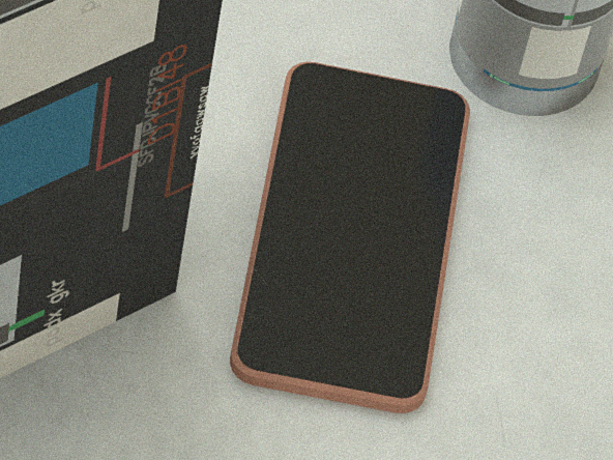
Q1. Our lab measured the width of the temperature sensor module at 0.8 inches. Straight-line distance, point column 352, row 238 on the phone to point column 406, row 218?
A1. About 0.9 inches apart.

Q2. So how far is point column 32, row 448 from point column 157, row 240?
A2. Approximately 3.3 inches.

